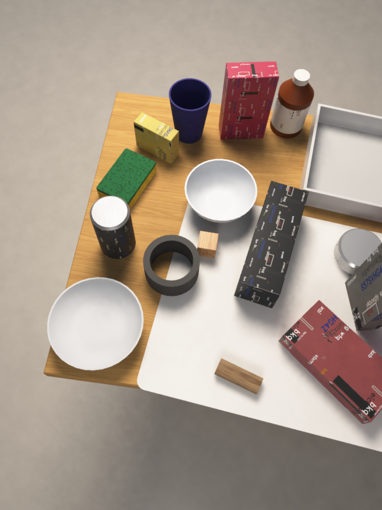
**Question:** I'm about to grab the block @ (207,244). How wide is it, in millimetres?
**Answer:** 34 millimeters

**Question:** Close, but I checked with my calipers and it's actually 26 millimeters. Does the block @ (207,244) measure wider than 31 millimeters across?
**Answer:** no

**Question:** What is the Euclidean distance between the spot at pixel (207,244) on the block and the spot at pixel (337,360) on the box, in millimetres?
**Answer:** 224 millimeters

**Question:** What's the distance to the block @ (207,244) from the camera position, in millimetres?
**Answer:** 627 millimeters

